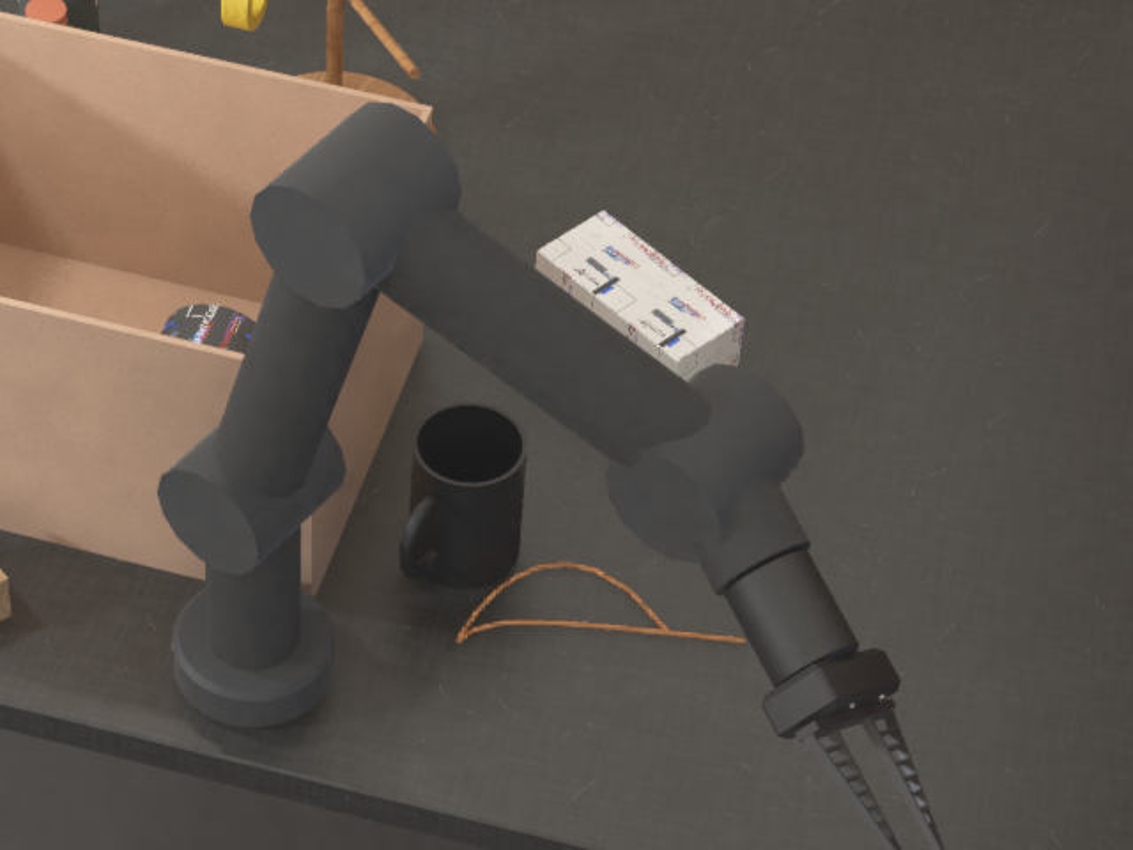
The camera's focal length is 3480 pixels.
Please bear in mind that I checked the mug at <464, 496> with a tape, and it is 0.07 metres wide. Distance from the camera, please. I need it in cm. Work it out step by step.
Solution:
Actual size ≈ 7.0 cm (your figure)
Edge pixels: (412, 488), (522, 502)
Size in pixels = sqrt((522 - 412)^2 + (502 - 488)^2) = 111 px
Depth = focal length * actual size / size in pixels = 3480 * 7.0 / 111 = 219.5 cm
